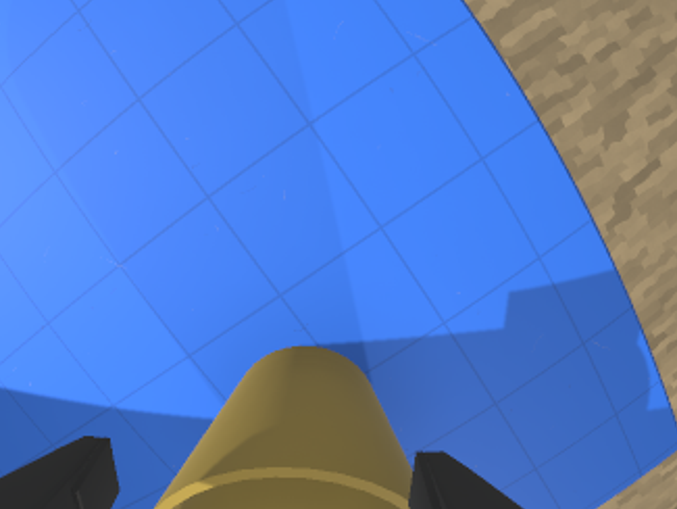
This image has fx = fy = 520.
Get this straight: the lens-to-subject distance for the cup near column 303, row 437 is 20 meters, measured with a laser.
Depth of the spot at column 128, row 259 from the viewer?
0.208 meters.
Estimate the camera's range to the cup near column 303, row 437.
That 20 meters doesn't fit this picture. I'd estimate 0.131 meters.
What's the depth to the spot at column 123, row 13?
0.184 meters.
